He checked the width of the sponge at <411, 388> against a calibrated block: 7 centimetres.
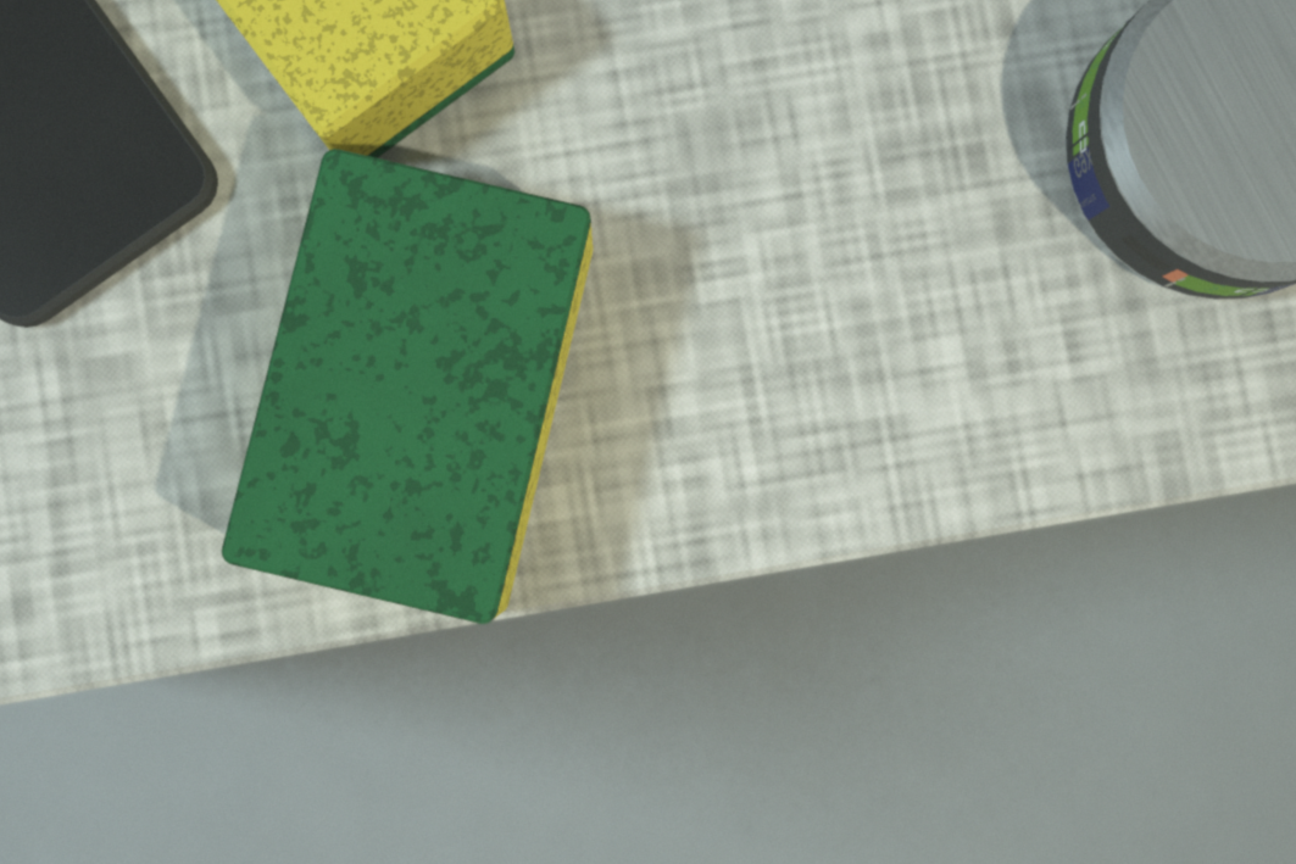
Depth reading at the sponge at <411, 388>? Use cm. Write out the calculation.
True size ≈ 7.0 cm (given)
Edge pixels: (272, 353), (552, 419)
Apparent size = √((552 − 272)² + (419 − 353)²) = 288 px
Focal length ≈ 1320 px
Distance = focal length × true size / apparent size = 1320 × 7.0 / 288 = 32.1 cm
